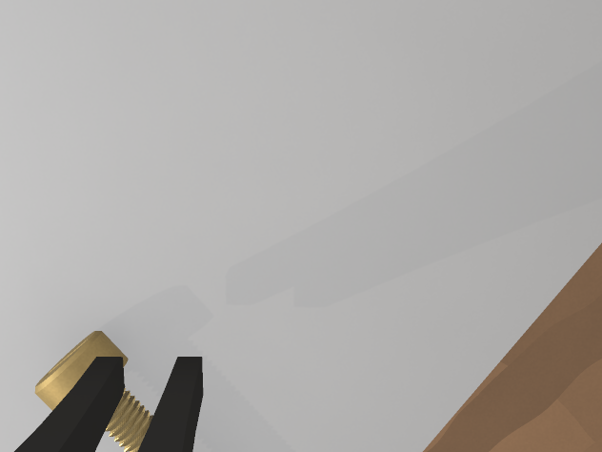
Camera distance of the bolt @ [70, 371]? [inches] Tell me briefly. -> Its depth is about 6 inches.
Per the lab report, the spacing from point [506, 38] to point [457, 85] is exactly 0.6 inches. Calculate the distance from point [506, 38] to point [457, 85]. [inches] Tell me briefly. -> Straight line: 0.6 inches.
